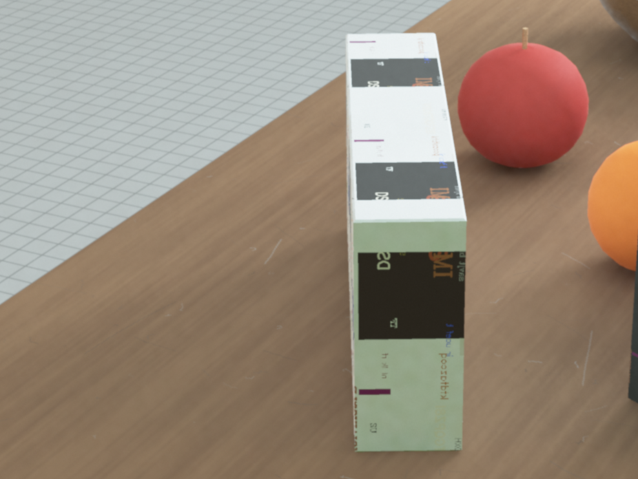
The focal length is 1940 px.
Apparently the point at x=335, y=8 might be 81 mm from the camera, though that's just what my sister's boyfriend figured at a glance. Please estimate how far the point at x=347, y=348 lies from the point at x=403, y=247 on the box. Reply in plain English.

Measured in 3D, the distance from the point at x=403, y=247 on the box to the point at x=347, y=348 is 117 mm.

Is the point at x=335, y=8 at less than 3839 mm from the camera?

Yes

